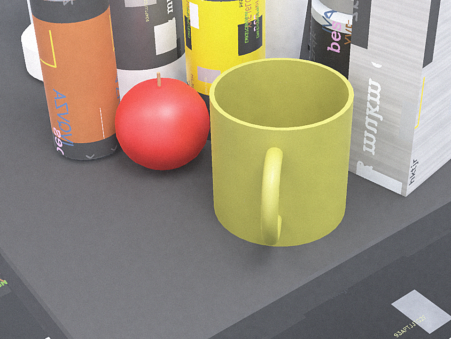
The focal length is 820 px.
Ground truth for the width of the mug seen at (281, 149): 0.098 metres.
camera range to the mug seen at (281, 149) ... 0.543 metres.
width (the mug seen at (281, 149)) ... 0.098 metres.
